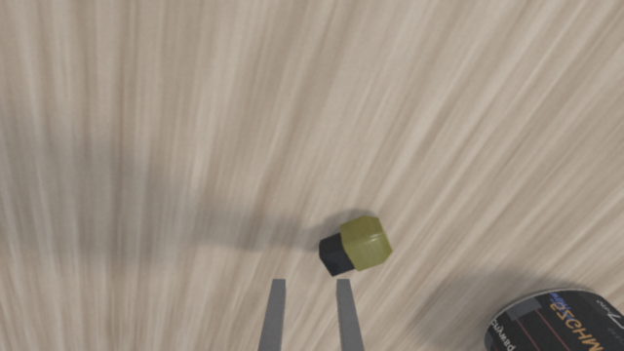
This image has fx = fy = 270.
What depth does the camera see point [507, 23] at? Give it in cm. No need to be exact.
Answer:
9
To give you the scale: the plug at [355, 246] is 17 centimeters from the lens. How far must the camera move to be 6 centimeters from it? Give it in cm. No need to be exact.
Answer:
11
